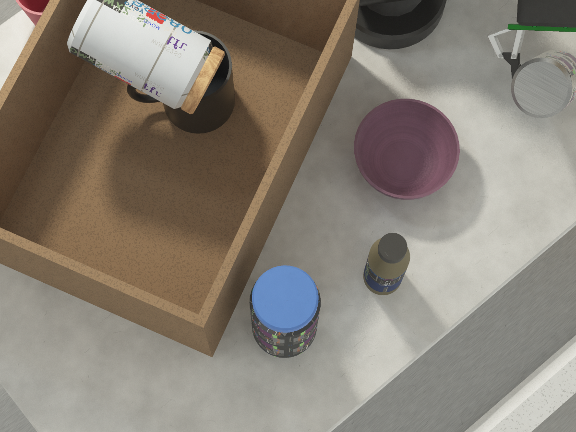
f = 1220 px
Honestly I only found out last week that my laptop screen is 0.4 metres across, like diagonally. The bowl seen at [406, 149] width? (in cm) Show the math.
Depth ~ 139.4 cm
Edge pixels: (354, 149), (459, 149)
Span in the image = 459 - 354 = 105 px
Actual span = depth * span in the image / focal length = 139.4 * 105 / 1220 = 12.0 cm
